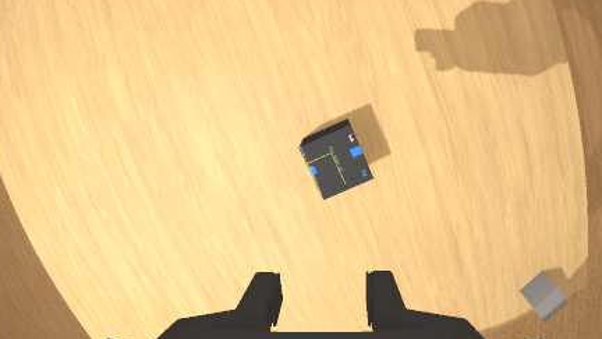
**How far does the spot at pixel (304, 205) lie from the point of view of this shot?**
Approx. 42.9 cm

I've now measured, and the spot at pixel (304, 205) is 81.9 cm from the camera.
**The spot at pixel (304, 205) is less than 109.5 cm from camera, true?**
Yes

